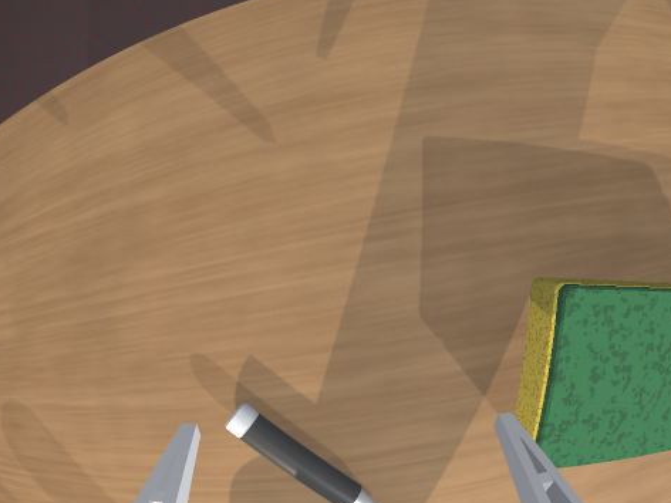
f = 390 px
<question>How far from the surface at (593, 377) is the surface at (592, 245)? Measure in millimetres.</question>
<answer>60 mm</answer>
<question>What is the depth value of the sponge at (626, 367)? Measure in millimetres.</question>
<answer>116 mm</answer>
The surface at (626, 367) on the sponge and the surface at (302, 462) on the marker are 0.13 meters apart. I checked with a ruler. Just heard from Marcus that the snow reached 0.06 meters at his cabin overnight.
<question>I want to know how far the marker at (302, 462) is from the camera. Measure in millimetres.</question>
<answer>140 mm</answer>
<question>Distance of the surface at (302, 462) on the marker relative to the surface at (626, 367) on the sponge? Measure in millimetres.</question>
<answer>130 mm</answer>
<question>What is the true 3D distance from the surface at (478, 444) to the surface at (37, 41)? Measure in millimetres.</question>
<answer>1856 mm</answer>
